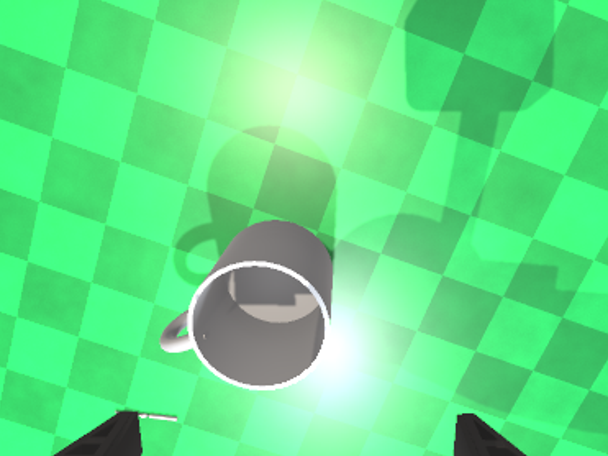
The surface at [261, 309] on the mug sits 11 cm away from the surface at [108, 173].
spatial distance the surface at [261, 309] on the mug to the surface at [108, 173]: 11 cm
